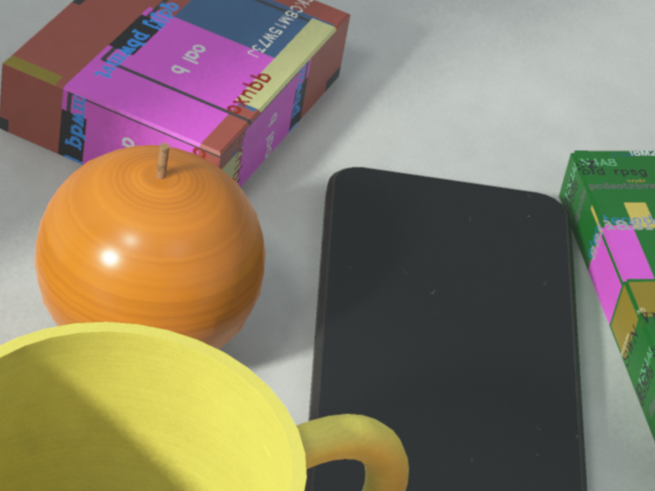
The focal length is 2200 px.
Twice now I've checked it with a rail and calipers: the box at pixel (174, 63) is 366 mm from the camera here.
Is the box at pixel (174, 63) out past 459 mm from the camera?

No

